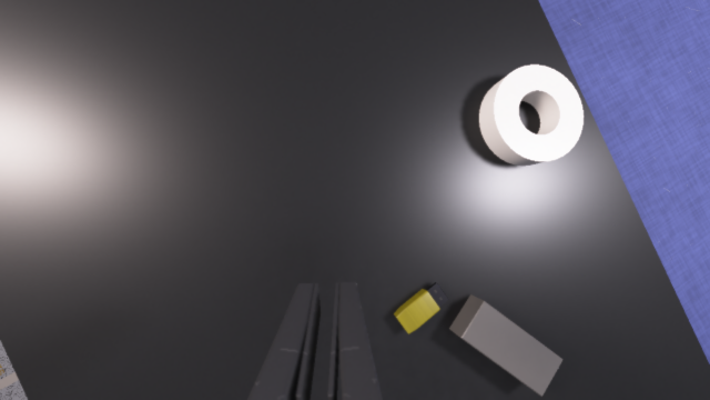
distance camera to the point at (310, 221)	20.7cm
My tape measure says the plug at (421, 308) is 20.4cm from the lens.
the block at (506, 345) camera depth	20cm
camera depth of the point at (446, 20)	23cm
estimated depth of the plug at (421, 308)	20.4cm
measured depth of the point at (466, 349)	21.6cm
